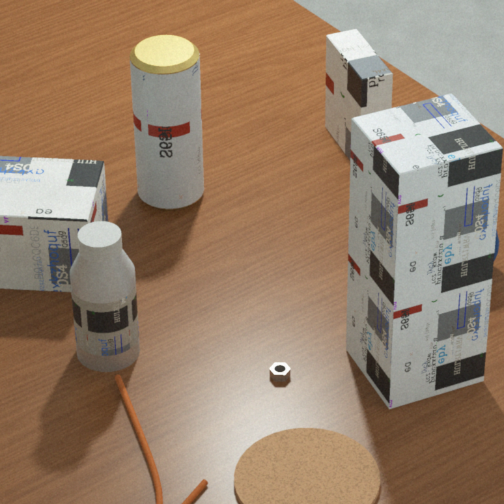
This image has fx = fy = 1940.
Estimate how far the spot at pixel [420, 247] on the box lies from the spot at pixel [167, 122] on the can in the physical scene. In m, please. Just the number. 0.29
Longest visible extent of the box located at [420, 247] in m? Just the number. 0.21
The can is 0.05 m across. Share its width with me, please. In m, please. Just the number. 0.05
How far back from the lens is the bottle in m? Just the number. 1.29
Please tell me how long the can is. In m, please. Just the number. 0.13
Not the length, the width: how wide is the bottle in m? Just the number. 0.04
